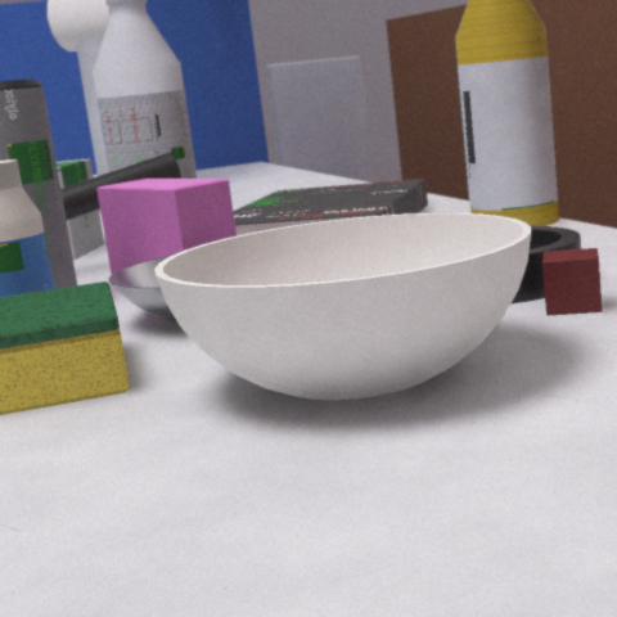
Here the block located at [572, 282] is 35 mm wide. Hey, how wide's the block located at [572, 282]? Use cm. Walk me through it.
Real span ≈ 3.5 cm (your figure)
No estimate is needed, so the answer is 3.5 cm.
